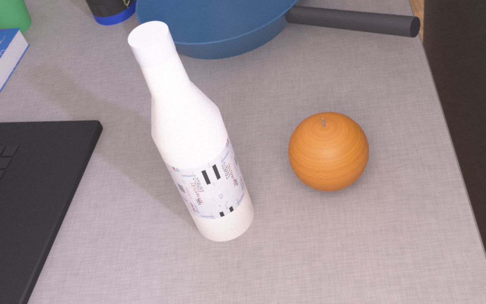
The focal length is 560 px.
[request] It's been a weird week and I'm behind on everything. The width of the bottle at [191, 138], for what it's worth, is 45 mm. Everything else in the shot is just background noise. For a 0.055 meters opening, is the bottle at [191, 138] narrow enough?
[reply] yep
